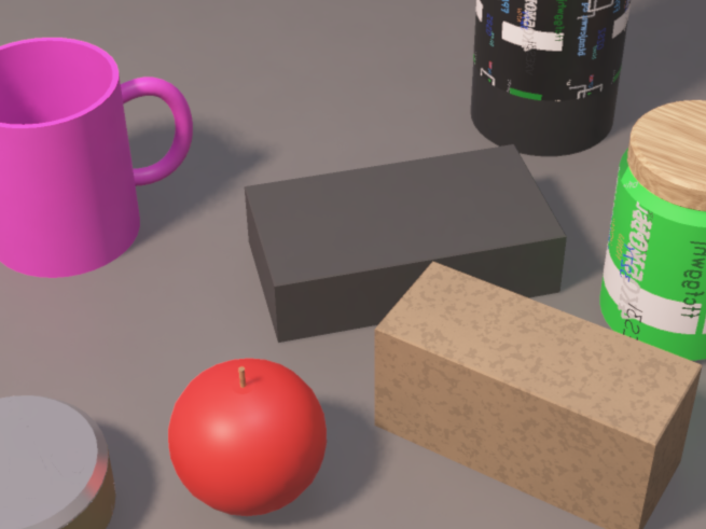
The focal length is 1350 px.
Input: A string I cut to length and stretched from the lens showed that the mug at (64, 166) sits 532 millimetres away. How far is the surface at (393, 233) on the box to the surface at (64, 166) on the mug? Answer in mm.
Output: 133 millimetres
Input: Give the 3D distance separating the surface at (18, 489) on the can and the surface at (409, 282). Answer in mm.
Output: 171 millimetres
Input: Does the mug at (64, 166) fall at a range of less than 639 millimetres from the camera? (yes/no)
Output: yes
